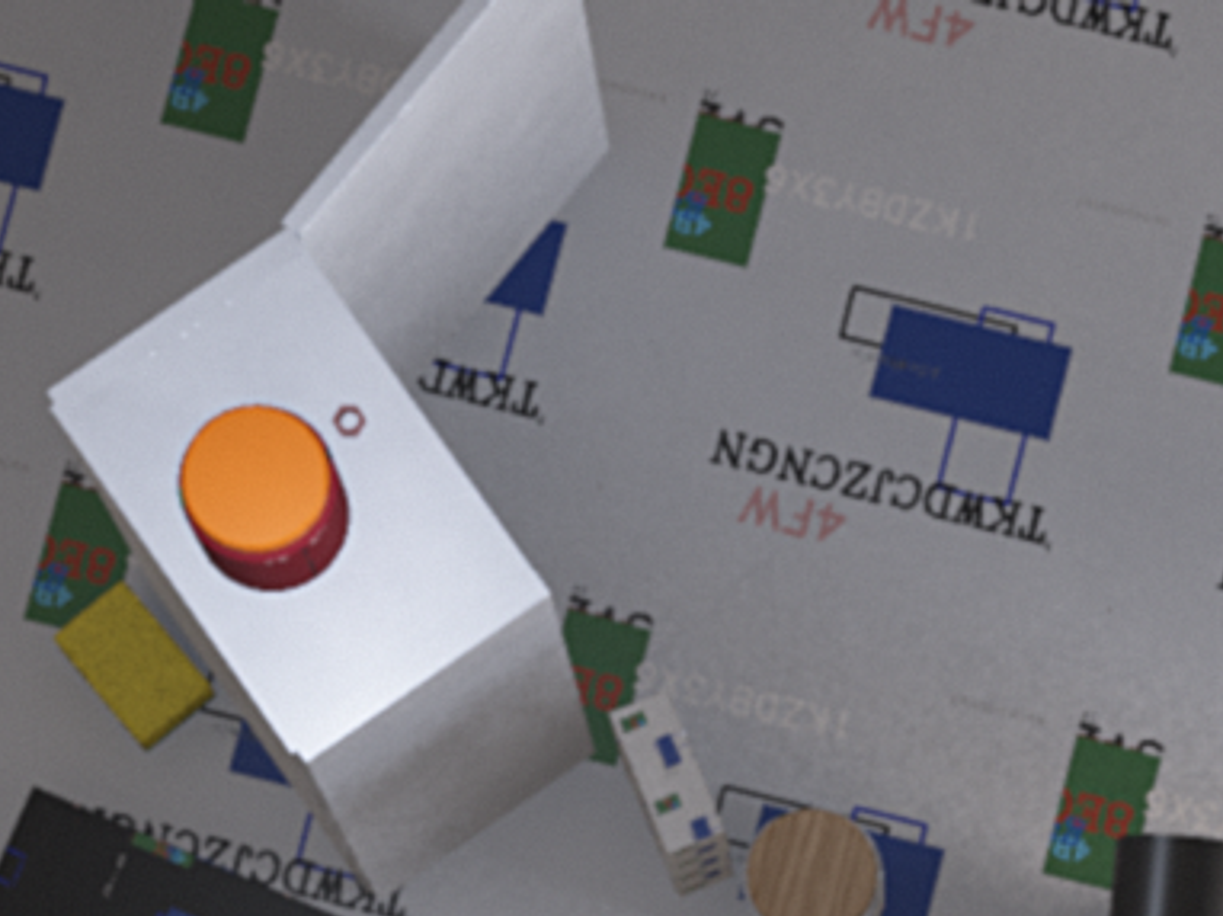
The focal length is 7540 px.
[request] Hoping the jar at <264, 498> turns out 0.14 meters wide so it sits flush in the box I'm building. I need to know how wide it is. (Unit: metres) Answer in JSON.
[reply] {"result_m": 0.08}
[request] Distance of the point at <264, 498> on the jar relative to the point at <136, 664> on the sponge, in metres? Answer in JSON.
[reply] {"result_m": 0.64}
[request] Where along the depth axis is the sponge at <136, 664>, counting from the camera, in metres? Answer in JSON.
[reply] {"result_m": 4.63}
